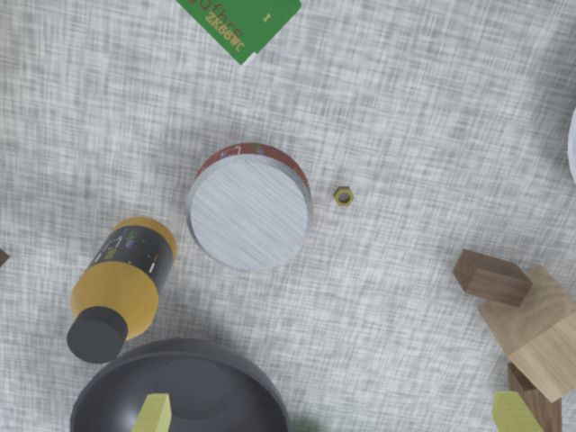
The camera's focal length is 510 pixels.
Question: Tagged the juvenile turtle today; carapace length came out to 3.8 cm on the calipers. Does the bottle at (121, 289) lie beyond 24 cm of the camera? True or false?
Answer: True.

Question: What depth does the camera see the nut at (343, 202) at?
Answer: 36.8 cm.

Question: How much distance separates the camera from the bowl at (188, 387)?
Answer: 43.5 cm.

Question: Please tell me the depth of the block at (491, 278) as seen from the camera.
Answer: 36.6 cm.

